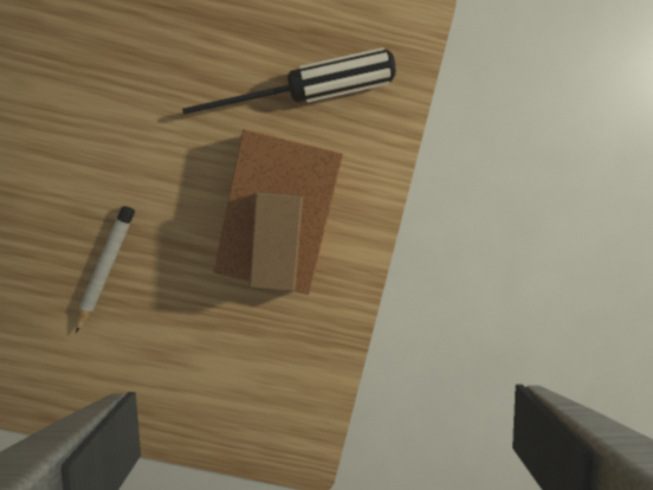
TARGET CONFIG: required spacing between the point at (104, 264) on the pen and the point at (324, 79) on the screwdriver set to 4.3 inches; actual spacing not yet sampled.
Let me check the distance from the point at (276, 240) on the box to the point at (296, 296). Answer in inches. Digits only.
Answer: 2.8
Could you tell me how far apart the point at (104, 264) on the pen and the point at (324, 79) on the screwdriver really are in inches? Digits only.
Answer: 8.1
